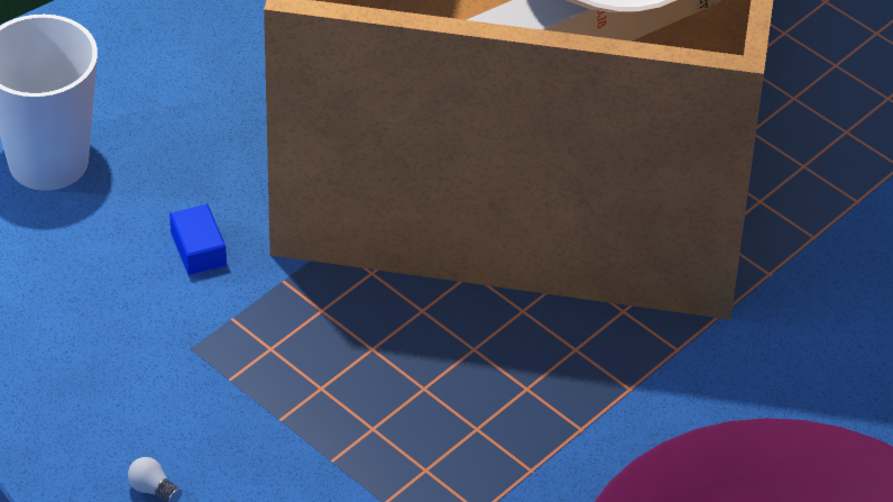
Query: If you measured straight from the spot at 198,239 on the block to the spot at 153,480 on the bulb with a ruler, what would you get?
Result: 19 cm.
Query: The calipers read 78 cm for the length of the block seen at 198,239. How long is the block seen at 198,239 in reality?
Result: That 78 cm doesn't fit this picture. I'd estimate 4 cm.
